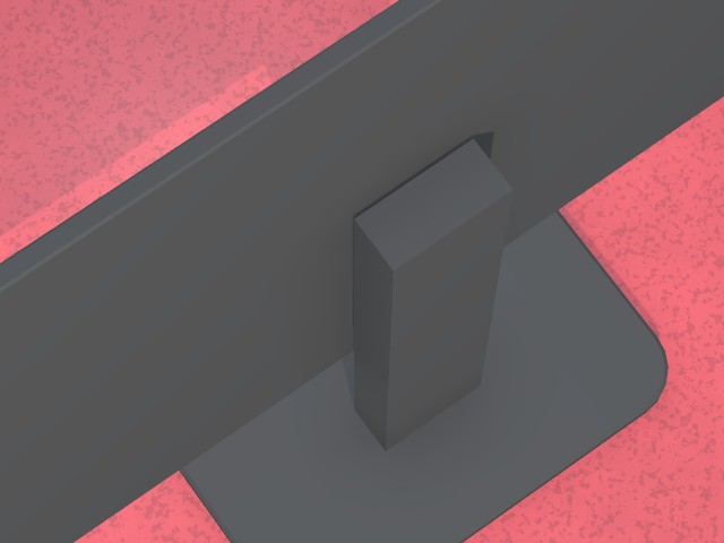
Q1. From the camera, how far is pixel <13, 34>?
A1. Approximately 131.5 cm.

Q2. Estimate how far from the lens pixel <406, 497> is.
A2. I'd estimate 123.2 cm.

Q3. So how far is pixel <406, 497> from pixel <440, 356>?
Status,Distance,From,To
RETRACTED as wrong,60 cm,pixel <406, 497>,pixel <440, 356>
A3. Close to 10.9 cm.

